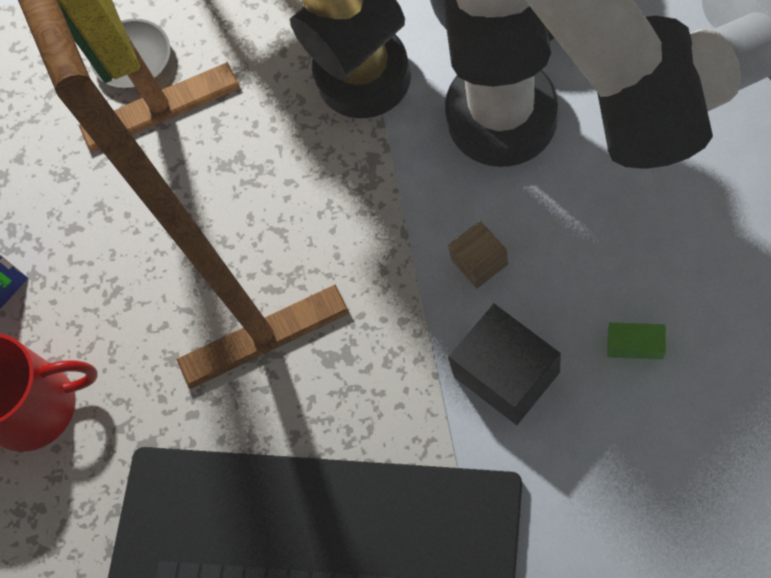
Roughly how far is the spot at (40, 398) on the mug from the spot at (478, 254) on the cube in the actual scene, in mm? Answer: Approx. 398 mm
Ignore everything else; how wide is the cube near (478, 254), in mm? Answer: Approx. 45 mm
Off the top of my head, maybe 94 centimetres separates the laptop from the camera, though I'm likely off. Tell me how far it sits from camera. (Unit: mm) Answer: Approx. 947 mm
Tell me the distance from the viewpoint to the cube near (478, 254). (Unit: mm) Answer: Approx. 1027 mm
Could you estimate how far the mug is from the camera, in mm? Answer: Approx. 947 mm
